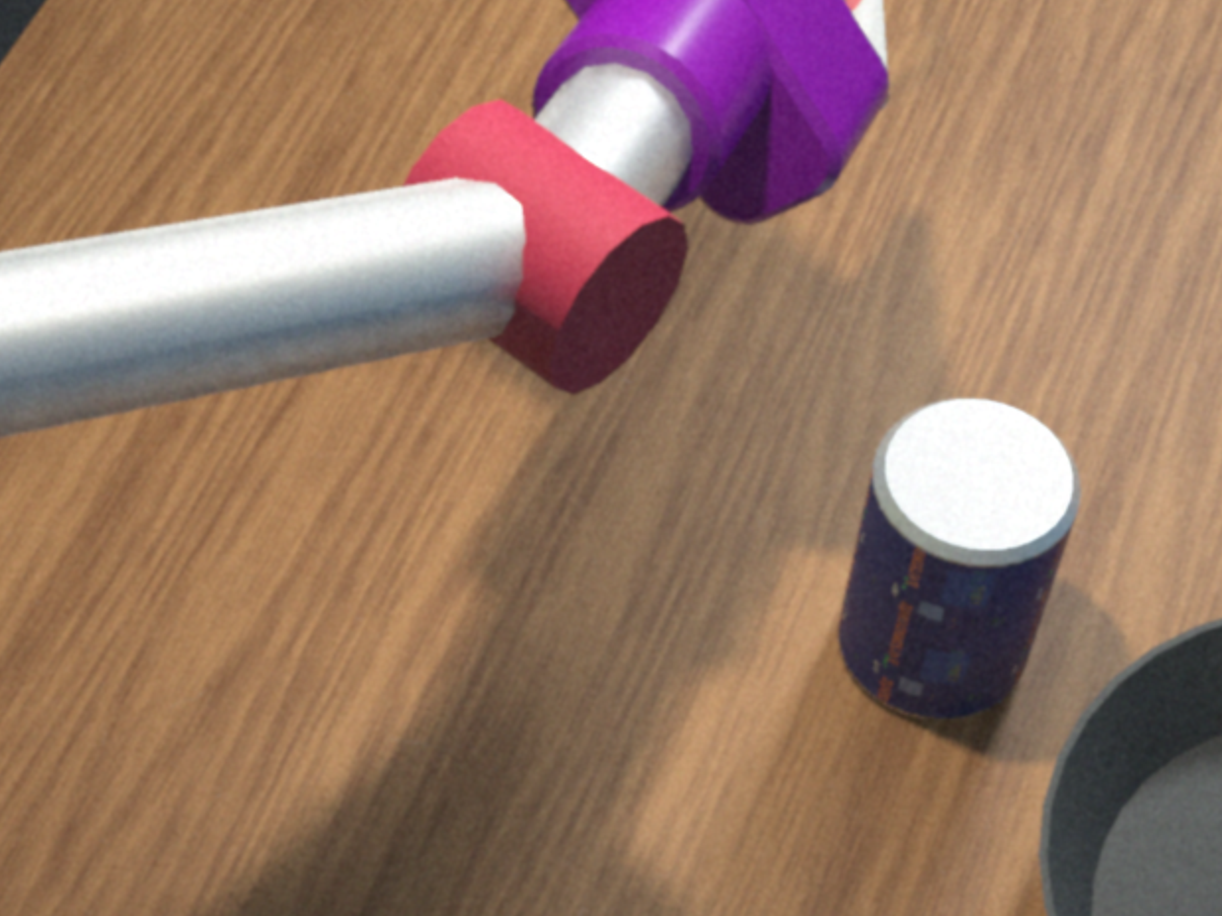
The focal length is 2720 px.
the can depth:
37.4 inches
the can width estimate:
2.8 inches
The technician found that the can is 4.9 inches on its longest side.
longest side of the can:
4.9 inches
